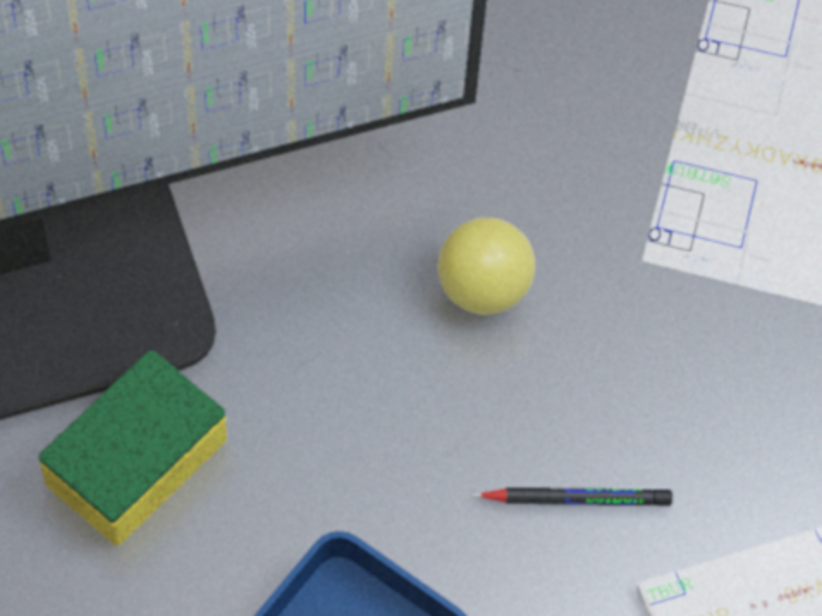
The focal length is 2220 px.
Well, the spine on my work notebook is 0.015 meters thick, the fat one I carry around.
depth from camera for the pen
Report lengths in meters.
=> About 1.24 meters from the camera.
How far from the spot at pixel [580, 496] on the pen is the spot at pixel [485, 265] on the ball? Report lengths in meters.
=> Roughly 0.14 meters in a straight line.
